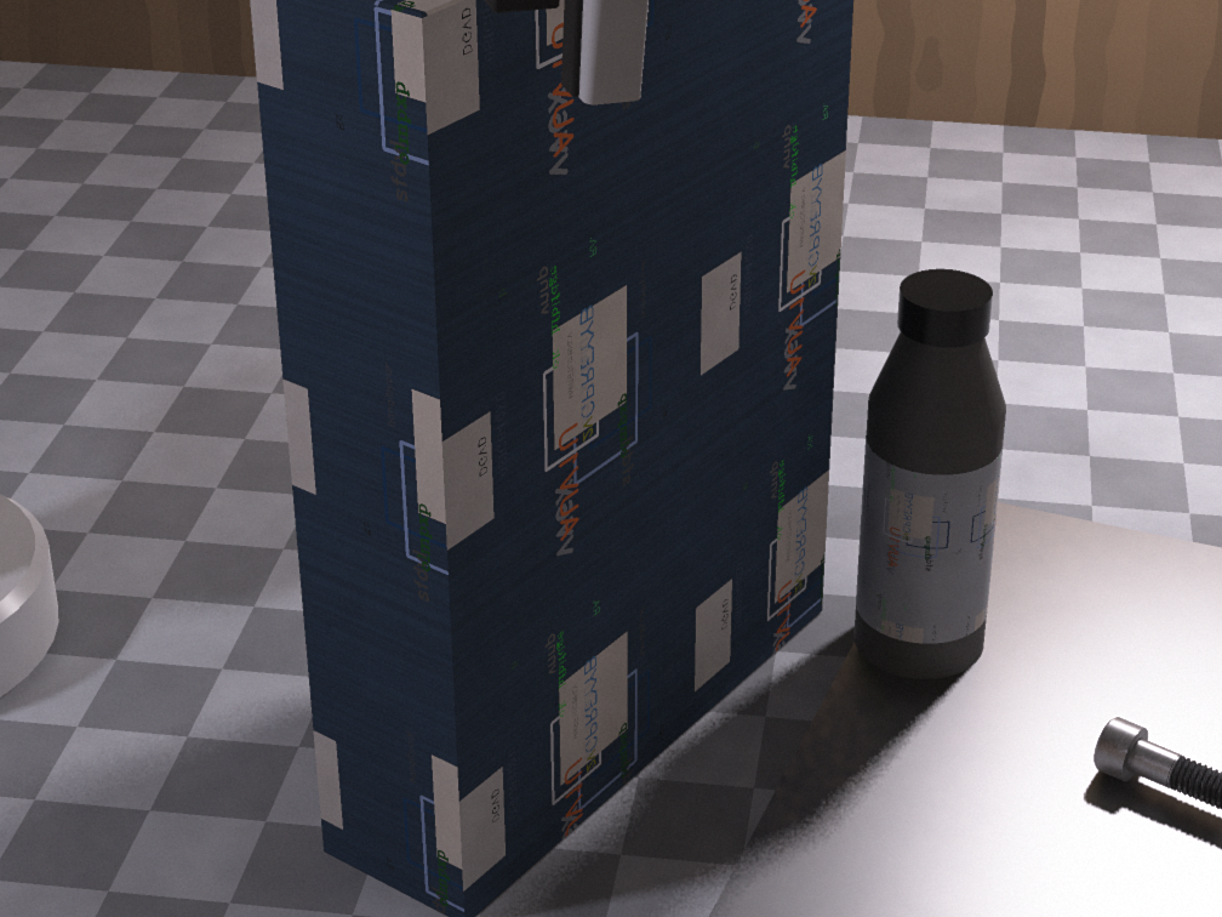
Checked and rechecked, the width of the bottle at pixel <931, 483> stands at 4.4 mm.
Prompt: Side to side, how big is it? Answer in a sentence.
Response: That 4.4 mm doesn't fit this picture. I'd estimate 4.4 cm.

